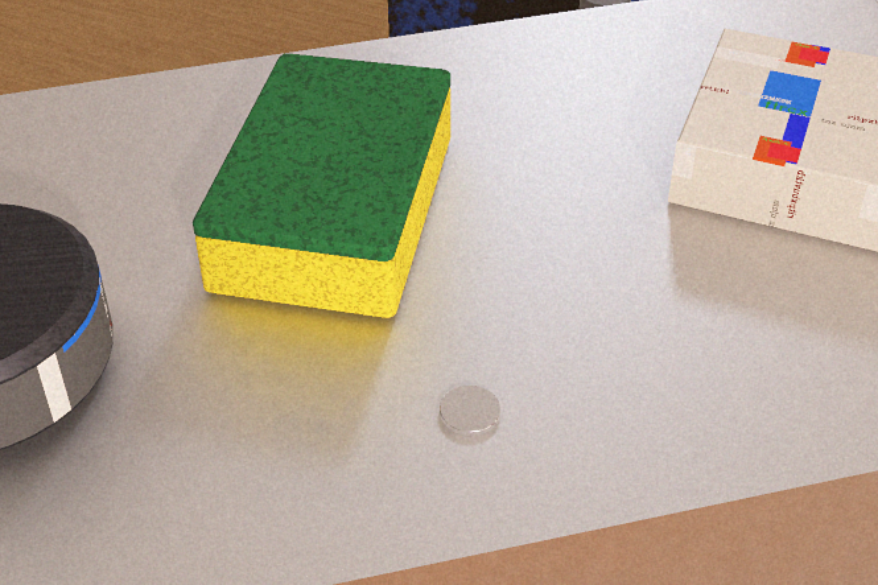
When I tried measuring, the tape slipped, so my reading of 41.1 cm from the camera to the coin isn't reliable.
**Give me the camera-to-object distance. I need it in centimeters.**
37.7

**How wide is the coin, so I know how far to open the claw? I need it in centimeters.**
1.8

